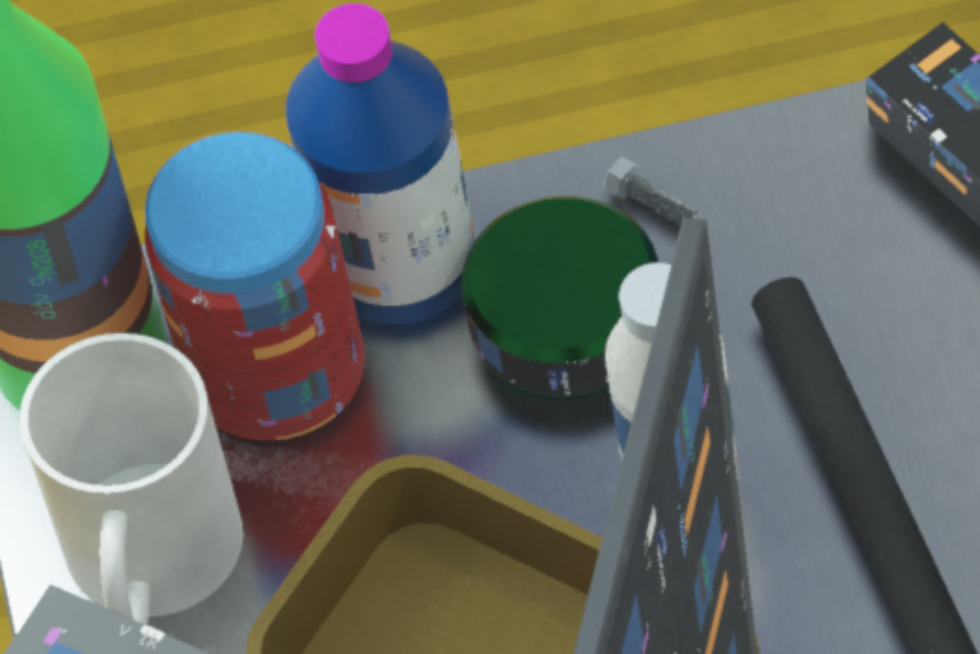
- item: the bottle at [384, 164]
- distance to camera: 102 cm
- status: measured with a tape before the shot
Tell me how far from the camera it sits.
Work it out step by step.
Distance = 102.0 cm (given)
Answer: 102.0 cm
